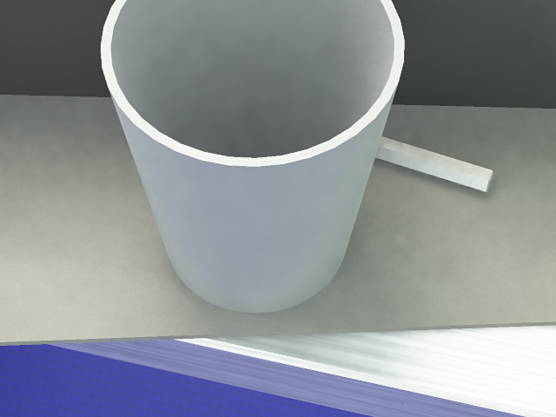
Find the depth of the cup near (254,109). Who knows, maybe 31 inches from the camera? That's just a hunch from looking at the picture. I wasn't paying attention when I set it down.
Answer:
Around 22.8 inches.
